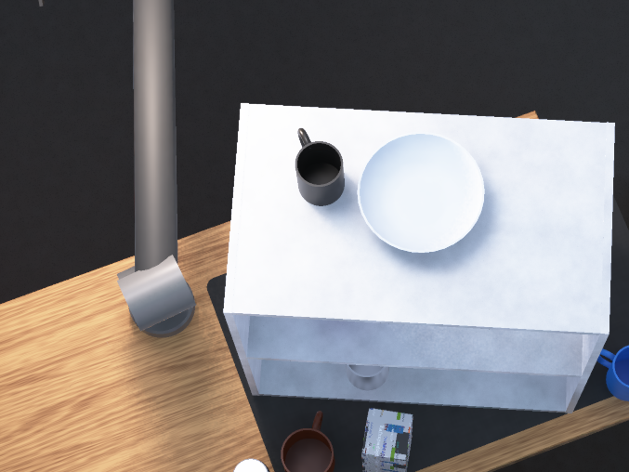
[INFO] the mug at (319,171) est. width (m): 0.07
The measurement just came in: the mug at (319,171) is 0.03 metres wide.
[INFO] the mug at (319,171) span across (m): 0.03
